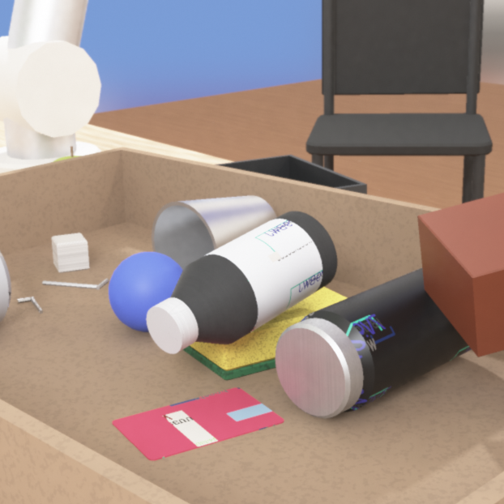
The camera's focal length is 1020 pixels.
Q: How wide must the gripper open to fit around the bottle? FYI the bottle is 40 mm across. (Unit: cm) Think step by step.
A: True size ≈ 4.0 cm (as stated)
So the width is 4.0 cm.
